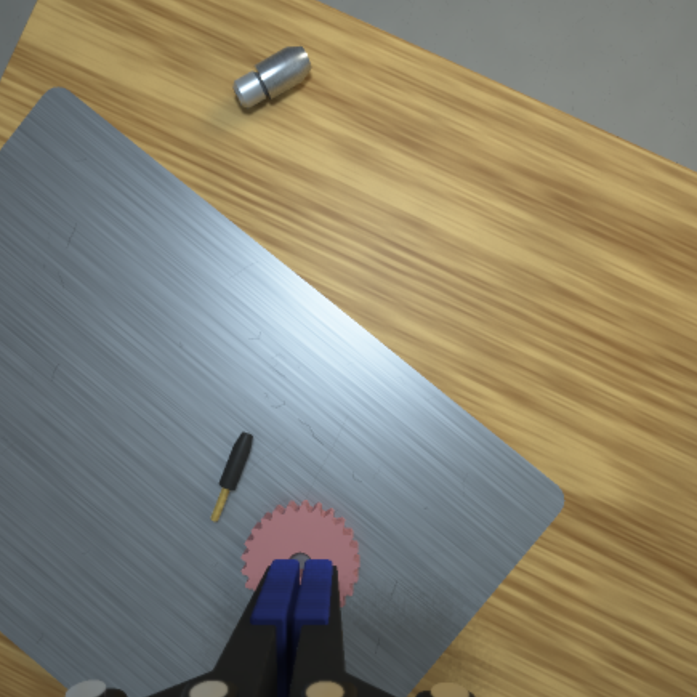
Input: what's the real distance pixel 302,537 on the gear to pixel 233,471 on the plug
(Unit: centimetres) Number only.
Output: 4.6
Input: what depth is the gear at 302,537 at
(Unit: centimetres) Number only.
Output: 25.9
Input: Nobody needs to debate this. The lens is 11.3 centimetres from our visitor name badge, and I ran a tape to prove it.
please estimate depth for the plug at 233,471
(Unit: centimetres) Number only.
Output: 26.4
